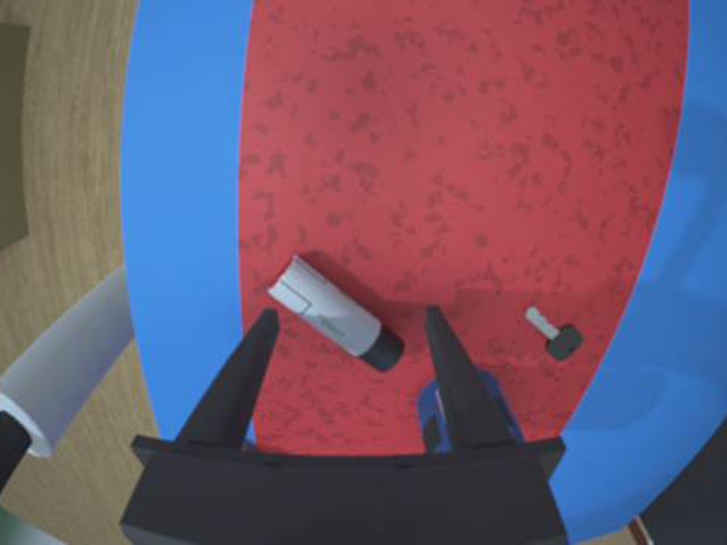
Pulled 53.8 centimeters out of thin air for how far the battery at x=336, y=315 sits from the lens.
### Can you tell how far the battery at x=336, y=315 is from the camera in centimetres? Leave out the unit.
16.1

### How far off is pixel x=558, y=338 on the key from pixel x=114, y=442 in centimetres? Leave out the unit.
200.3

